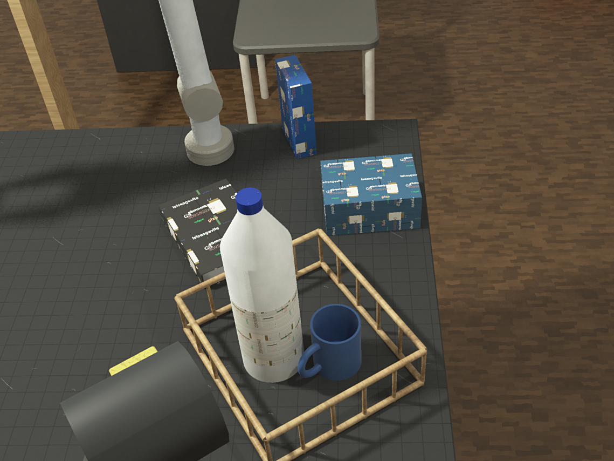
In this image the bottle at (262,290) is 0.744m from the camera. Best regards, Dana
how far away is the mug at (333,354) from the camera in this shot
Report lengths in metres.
0.816m

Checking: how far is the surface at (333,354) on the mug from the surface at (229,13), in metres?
1.672m

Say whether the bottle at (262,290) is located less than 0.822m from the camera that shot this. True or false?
true

